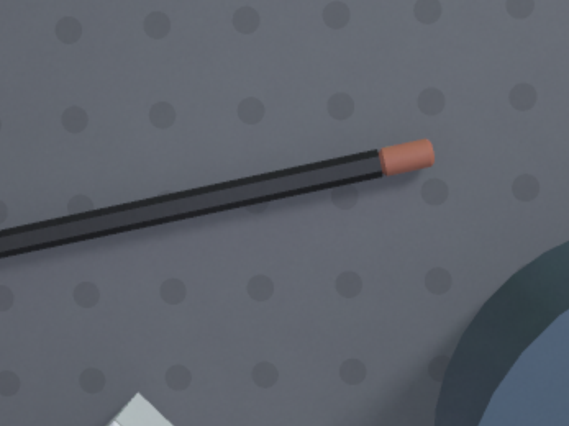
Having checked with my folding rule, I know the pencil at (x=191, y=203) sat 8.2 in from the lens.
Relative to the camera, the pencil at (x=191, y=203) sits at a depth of 8.2 in.
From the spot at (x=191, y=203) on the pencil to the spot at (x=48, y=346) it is 2.1 in.
